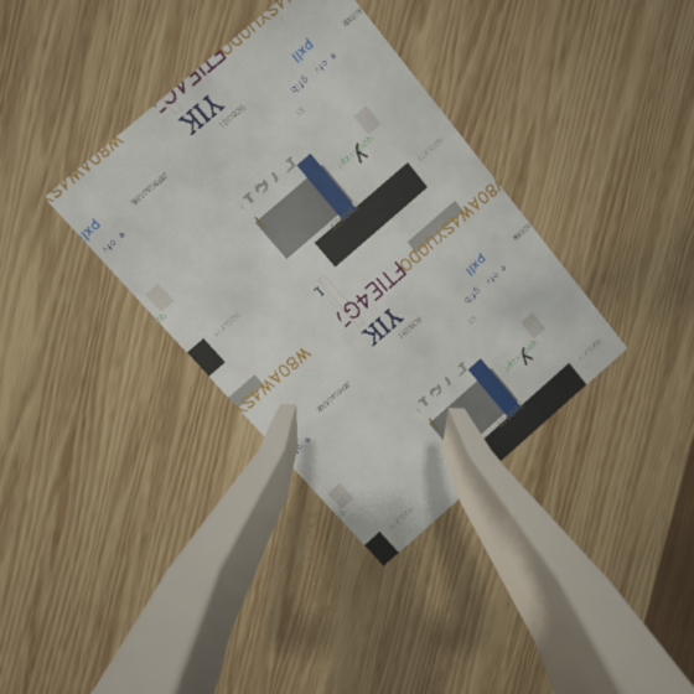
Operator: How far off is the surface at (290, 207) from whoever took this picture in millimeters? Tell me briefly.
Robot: The camera is separated from the surface at (290, 207) by 215 mm.
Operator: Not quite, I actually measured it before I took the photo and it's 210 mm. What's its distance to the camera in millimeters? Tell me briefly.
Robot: The distance between the lens and the surface at (290, 207) is 210 mm.
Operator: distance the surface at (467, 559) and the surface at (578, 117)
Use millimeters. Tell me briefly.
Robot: Taking depth into account, the surface at (467, 559) and the surface at (578, 117) are 280 mm apart.
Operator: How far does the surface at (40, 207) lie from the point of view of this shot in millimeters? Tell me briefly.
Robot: The surface at (40, 207) sits 200 mm from the camera.
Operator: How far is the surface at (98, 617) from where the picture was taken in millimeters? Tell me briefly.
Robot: The camera sees the surface at (98, 617) at a depth of 214 mm.
